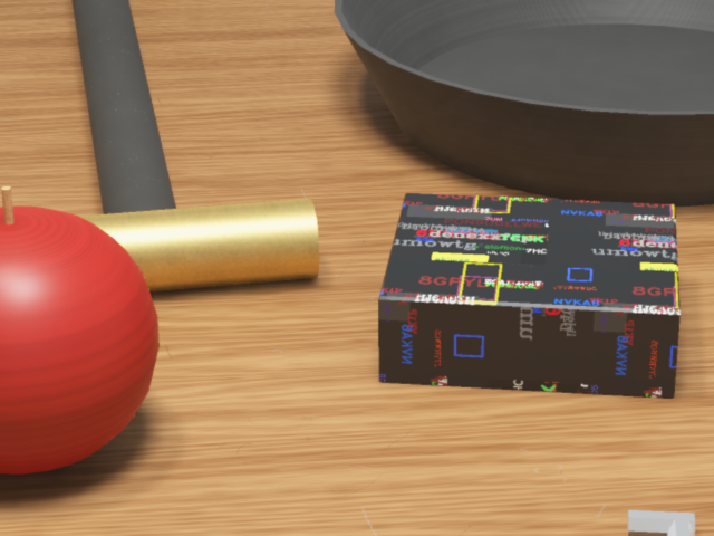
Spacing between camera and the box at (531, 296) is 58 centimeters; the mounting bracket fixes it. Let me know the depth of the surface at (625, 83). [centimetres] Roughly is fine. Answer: The camera is 81 centimeters from the surface at (625, 83).
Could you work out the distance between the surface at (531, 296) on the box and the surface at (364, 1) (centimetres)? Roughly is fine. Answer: I get 26 centimeters.
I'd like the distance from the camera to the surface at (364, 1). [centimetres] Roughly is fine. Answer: The camera is 80 centimeters from the surface at (364, 1).
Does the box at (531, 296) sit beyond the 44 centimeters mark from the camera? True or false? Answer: true
